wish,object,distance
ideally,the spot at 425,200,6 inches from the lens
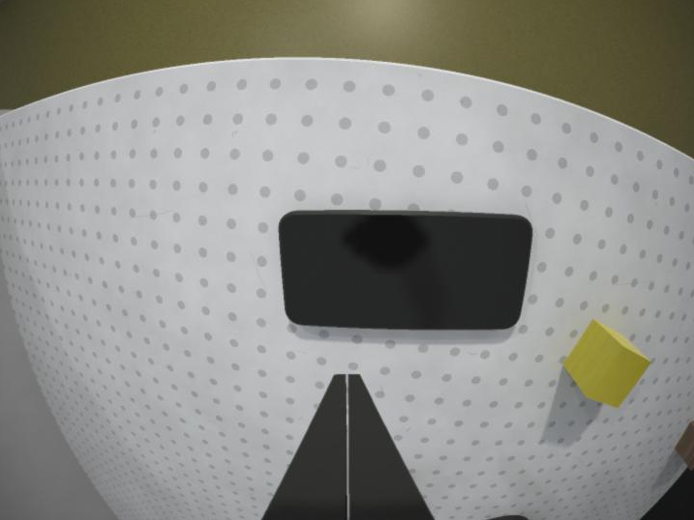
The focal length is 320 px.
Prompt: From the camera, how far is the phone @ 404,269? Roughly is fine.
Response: I'd say 7 inches.

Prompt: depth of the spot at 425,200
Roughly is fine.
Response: Looks like 7 inches.

